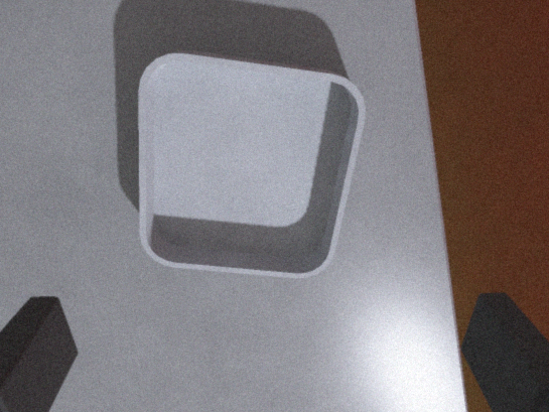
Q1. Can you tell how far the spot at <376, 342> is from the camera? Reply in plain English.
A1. The camera is separated from the spot at <376, 342> by 9.9 in.

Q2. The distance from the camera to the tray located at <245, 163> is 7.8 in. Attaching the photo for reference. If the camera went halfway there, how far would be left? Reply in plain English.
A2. Going by the figure you gave, it's 3.9 in.

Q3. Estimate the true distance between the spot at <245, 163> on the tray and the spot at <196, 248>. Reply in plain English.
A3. The 3D distance between the spot at <245, 163> on the tray and the spot at <196, 248> comes to 2.1 in.

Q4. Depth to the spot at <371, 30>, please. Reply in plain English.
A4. In camera coordinates, the spot at <371, 30> has a depth of 7 in.

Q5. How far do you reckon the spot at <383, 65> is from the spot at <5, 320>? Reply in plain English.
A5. Straight-line distance, the spot at <383, 65> to the spot at <5, 320>: 9.8 in.

